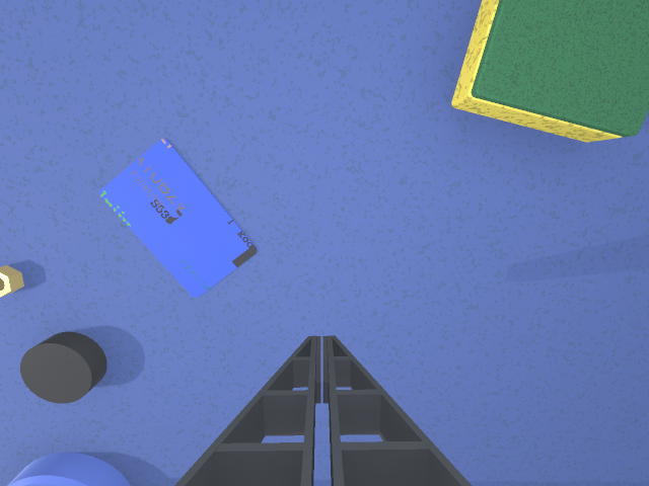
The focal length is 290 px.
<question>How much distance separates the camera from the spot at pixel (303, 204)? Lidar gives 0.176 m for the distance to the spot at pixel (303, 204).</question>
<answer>No need to estimate: it's 0.176 m.</answer>
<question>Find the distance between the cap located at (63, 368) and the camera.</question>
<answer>0.181 m from the camera.</answer>
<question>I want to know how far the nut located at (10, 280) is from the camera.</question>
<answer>The depth is 0.175 m.</answer>
